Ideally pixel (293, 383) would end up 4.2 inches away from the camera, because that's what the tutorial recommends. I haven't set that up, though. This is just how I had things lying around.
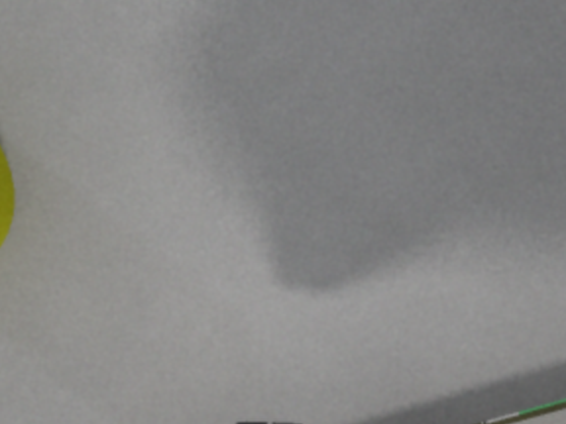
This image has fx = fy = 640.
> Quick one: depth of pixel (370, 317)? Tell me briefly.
Maybe 5.4 inches.
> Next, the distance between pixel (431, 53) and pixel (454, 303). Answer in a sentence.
It comes to 2 inches.
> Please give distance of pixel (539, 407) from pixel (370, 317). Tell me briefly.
~1.5 inches
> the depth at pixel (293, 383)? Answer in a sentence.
The depth is 5.7 inches.
